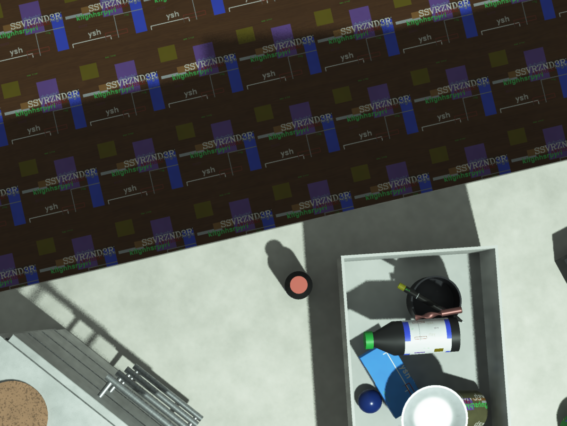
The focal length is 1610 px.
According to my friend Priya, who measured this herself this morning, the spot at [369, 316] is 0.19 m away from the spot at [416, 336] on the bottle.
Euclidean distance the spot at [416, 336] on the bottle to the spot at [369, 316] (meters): 0.19
